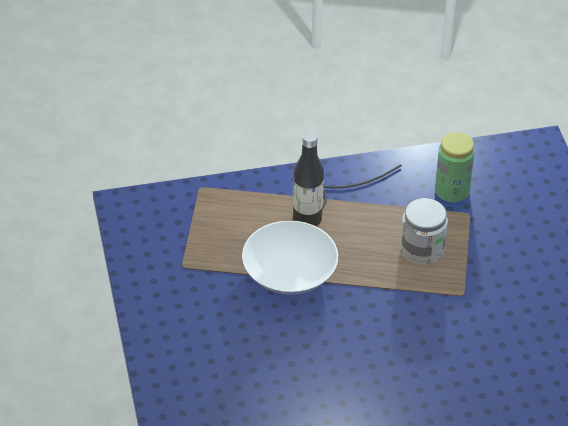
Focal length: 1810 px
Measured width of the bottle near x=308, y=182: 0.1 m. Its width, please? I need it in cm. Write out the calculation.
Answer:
Real size: about 10.0 cm, as given
Answer: 10.0 cm
